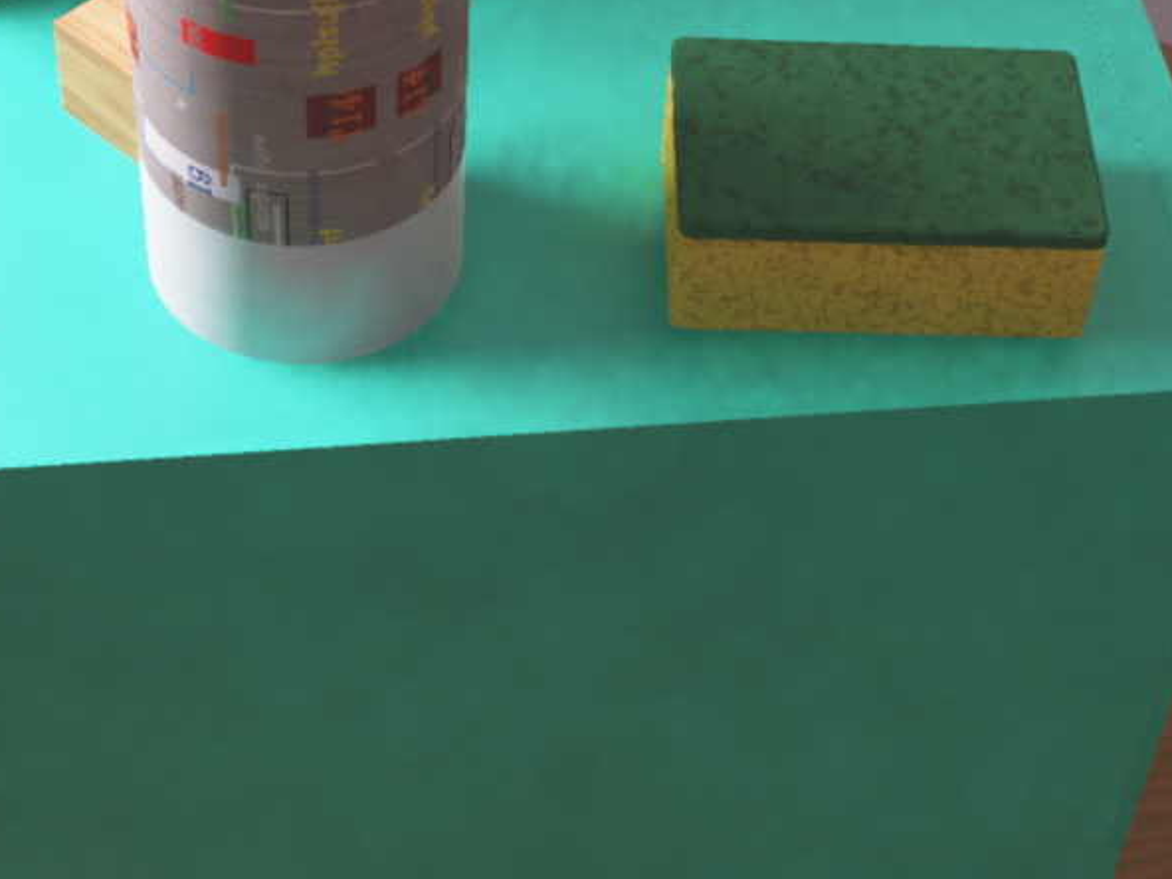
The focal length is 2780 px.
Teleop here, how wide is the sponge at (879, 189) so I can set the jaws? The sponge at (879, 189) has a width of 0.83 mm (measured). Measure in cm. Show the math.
0.83 mm can't be right, so I'll go by the picture.
Depth ~ 68.3 cm
Edge pixels: (881, 331), (888, 44)
Size in the image = sqrt((888 - 881)**2 + (331 - 44)**2) = 287 px
Actual size = depth * size in the image / focal length = 68.3 * 287 / 2780 = 7.1 cm
